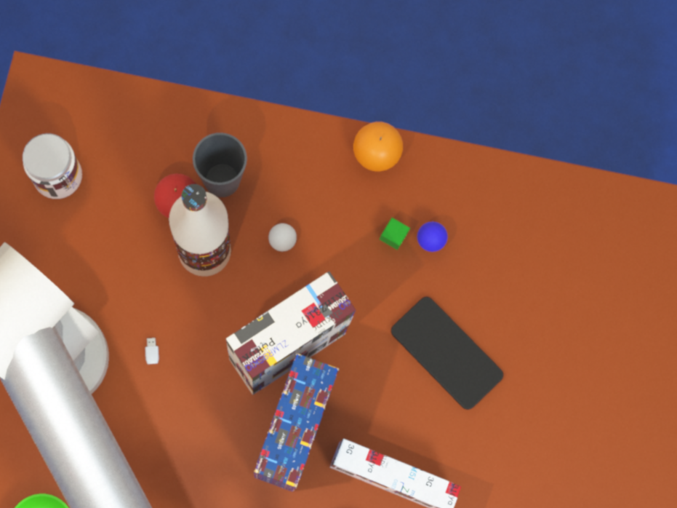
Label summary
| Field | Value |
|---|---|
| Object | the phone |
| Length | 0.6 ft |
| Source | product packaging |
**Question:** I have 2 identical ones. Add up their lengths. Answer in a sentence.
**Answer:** Going by the figure you gave, it's 1.2 ft.

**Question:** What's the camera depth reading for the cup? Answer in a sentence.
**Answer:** The camera is 6.8 ft from the cup.

